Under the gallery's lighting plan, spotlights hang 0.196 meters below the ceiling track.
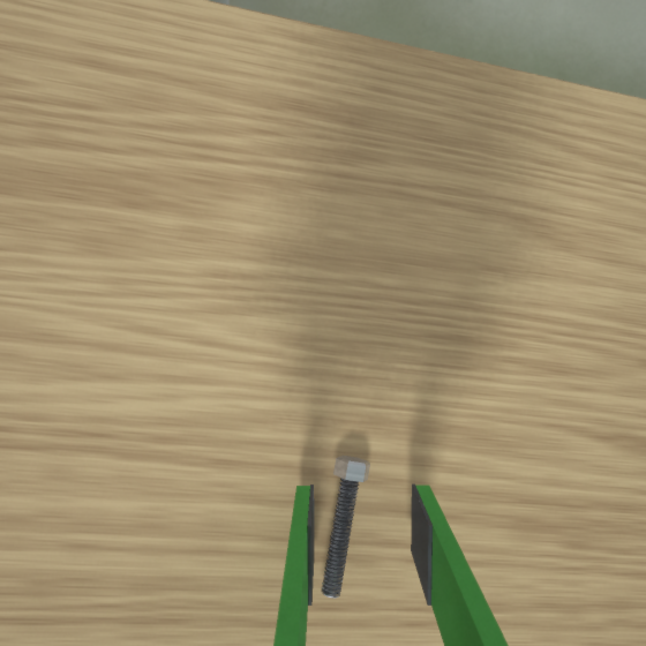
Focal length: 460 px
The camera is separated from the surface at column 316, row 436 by 0.142 meters.
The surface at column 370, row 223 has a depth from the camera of 0.15 meters.
